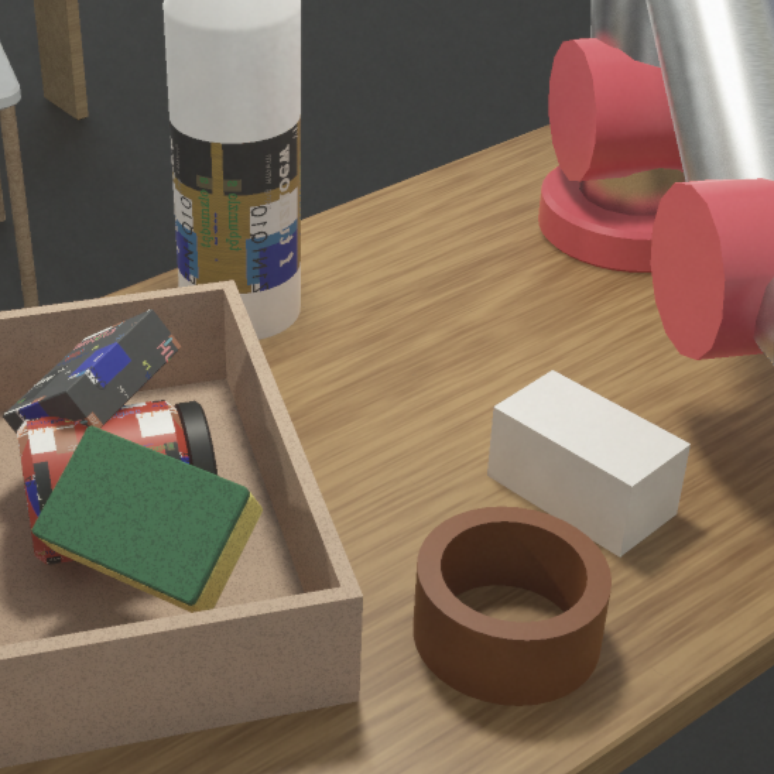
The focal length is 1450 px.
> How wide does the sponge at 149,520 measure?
7 centimeters
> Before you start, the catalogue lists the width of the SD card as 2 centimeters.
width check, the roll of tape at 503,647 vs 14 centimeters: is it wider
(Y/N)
N
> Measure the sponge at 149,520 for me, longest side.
10 centimeters
